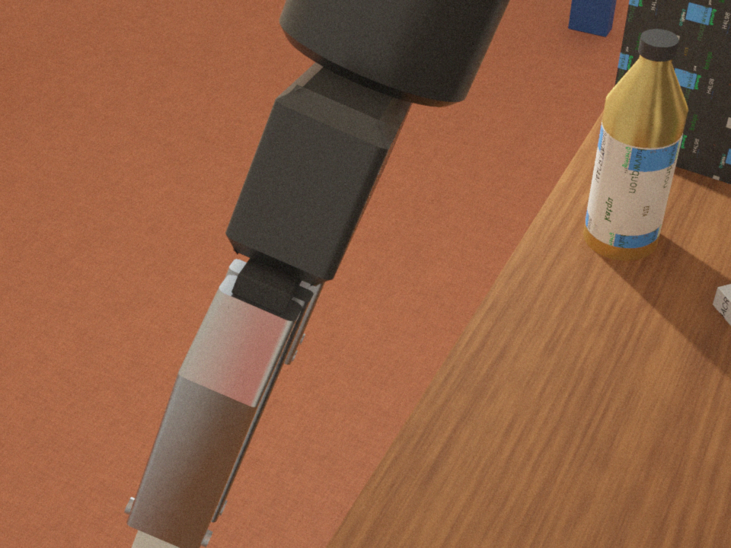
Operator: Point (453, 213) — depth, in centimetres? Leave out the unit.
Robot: 235.7
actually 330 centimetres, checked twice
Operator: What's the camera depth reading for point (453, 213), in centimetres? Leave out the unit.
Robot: 330
